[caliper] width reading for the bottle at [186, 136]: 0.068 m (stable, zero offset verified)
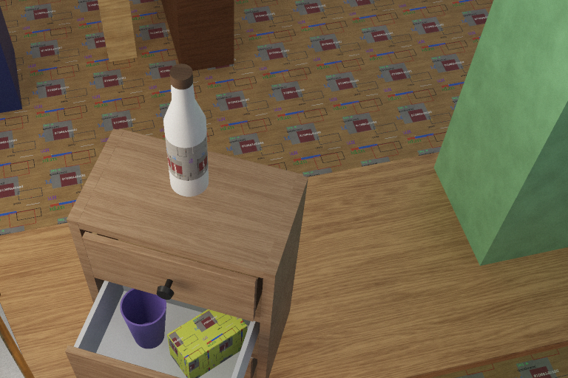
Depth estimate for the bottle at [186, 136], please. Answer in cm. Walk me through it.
True size = 6.8 cm, as given
Edges: (164, 131), (206, 128)
Apparent size = √((206 - 164)² + (131 - 128)²) = 42 px
Focal length ≈ 770 px
Distance from the camera = focal length × true size / apparent size = 770 × 6.8 / 42 = 124.7 cm
